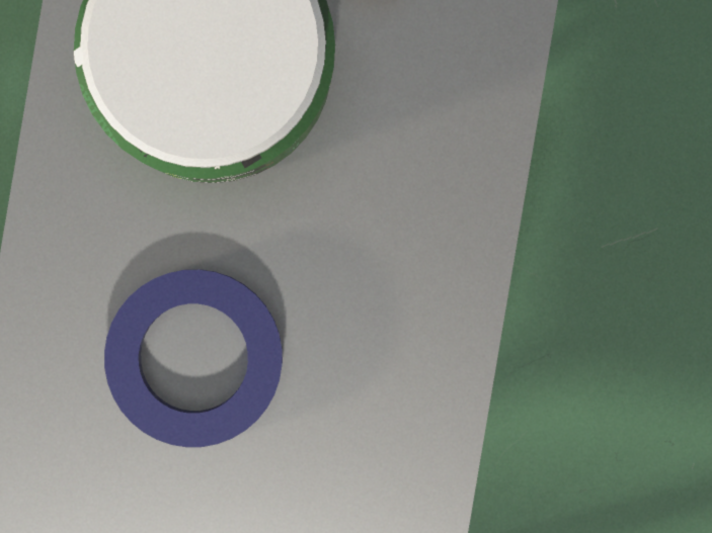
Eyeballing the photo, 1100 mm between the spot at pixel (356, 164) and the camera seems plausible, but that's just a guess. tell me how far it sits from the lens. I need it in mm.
1164 mm

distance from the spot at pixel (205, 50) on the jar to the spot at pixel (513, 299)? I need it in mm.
554 mm

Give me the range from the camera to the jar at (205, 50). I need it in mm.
1051 mm

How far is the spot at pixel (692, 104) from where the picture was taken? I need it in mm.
1591 mm

